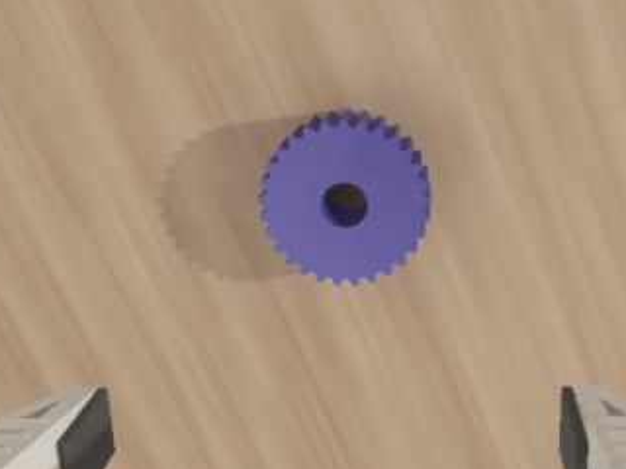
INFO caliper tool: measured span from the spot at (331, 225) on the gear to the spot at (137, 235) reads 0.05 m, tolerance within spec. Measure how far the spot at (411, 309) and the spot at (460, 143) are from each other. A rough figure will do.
0.04 m
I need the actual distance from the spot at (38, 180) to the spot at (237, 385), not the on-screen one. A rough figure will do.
0.07 m
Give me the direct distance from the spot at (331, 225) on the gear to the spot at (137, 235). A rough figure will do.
0.05 m
